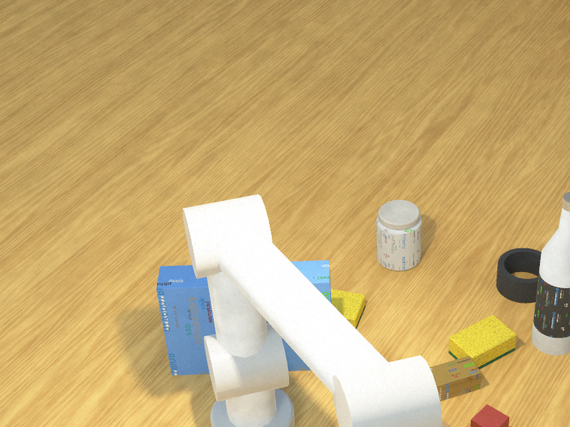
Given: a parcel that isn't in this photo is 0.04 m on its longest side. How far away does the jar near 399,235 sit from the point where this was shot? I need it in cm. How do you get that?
Physical size: about 12.8 cm
Edge pixels: (399, 200), (399, 270)
Size in the image = 270 - 200 = 70 px
Focal length: about 1080 px
Depth = focal length * physical size / size in the image = 1080 * 12.8 / 70 = 197.5 cm
